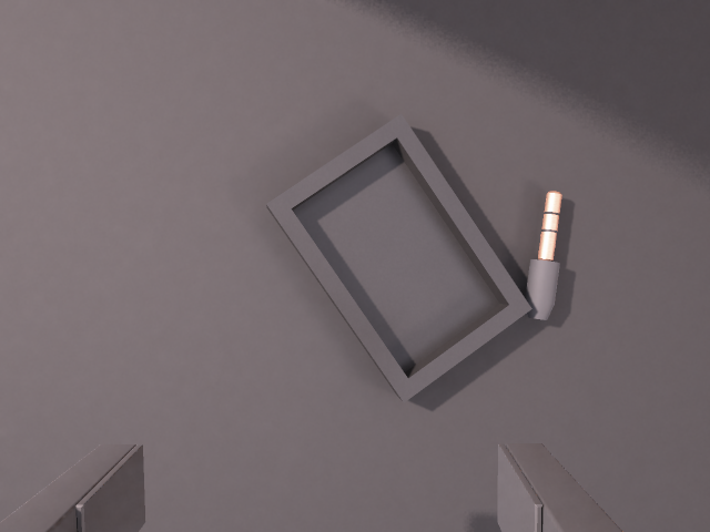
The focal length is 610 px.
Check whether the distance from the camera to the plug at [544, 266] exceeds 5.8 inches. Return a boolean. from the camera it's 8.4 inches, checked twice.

true

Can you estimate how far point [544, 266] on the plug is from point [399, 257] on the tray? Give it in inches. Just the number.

2

